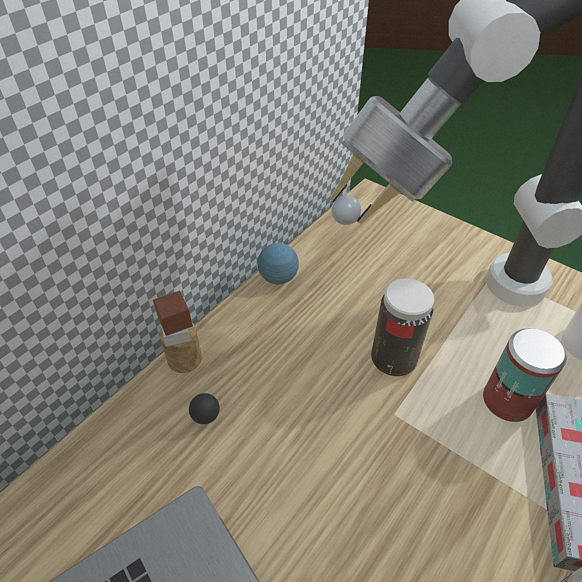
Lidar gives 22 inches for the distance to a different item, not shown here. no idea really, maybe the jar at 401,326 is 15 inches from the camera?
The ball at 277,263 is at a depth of 32 inches.
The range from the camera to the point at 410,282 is 26 inches.
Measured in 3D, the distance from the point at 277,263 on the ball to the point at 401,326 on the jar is 9 inches.
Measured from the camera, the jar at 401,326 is 26 inches away.
